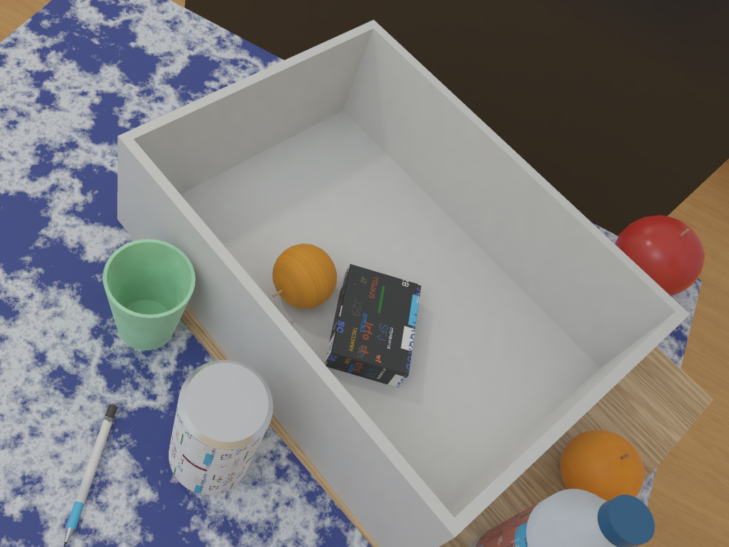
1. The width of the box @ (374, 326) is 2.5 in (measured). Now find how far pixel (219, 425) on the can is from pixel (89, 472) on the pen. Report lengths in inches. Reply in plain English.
5 in
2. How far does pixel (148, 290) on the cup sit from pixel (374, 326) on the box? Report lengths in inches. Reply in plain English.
Straight line: 7 in.
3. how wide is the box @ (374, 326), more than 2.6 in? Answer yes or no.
No
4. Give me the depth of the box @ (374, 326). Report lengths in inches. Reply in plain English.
Depth: 23.2 in.
